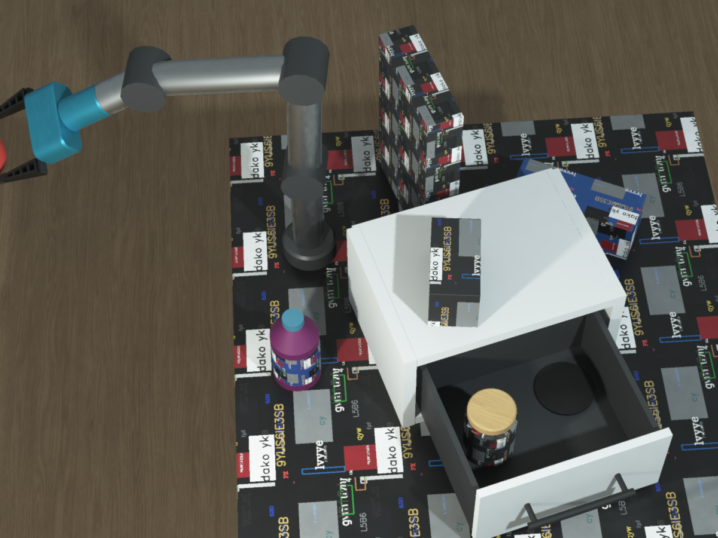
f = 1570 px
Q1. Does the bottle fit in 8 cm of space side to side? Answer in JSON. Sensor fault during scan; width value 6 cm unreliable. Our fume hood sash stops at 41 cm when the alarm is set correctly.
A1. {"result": true}

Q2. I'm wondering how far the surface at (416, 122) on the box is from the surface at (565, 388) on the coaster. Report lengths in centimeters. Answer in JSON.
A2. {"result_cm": 43}

